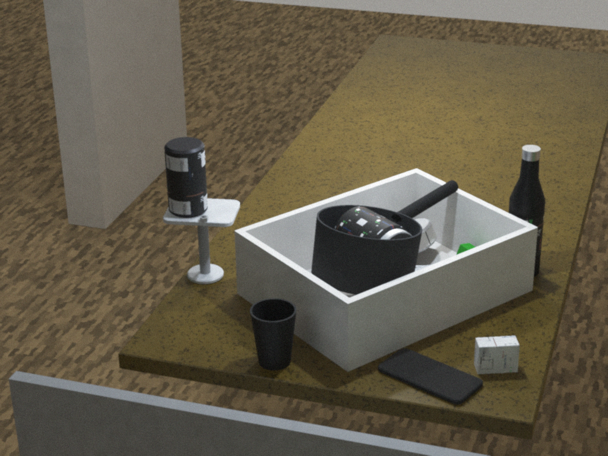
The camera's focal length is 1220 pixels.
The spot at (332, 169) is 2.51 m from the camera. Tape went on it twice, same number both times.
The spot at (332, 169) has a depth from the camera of 2.51 m.
